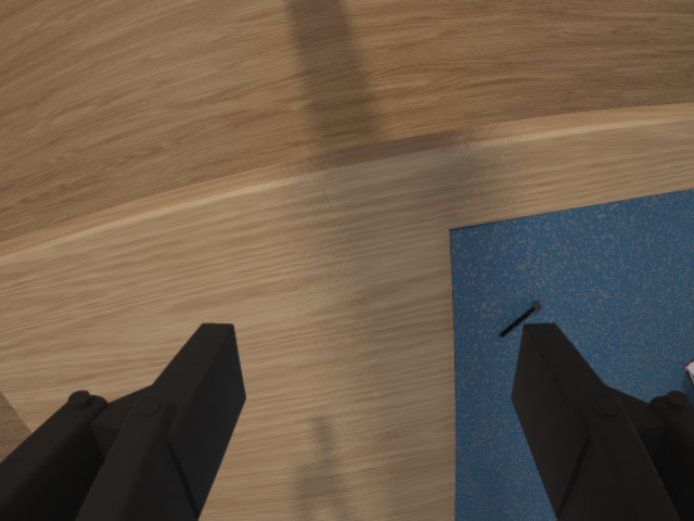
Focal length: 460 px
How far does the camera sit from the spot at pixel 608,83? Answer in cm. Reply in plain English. Relative to the camera, the spot at pixel 608,83 sits at a depth of 99 cm.
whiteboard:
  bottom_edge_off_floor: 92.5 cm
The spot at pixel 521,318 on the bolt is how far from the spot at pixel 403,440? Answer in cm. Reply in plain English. Straight-line distance, the spot at pixel 521,318 on the bolt to the spot at pixel 403,440: 10.3 cm.
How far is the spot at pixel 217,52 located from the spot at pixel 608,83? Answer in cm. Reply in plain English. Measured point to point, the spot at pixel 217,52 and the spot at pixel 608,83 are 95.9 cm apart.
